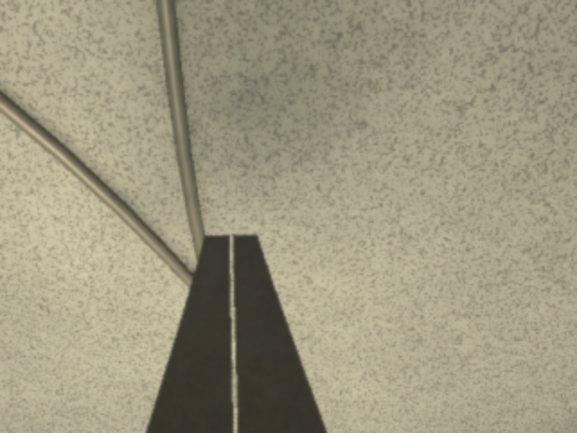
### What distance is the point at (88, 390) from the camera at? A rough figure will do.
23 centimeters

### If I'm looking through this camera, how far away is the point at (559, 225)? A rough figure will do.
19 centimeters

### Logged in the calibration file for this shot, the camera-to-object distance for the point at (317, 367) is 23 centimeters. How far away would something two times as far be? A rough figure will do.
46 centimeters

